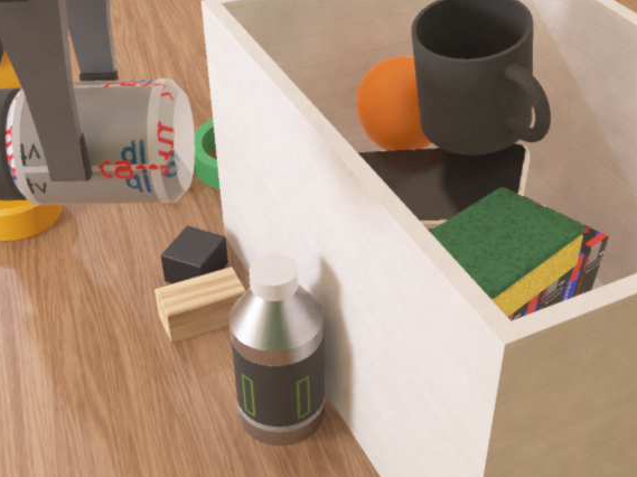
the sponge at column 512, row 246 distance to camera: 57.4cm
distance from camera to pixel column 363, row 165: 52.6cm
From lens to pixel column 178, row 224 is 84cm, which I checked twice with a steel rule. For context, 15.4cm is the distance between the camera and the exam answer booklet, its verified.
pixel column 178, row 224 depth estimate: 84cm
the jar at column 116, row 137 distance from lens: 44.3cm
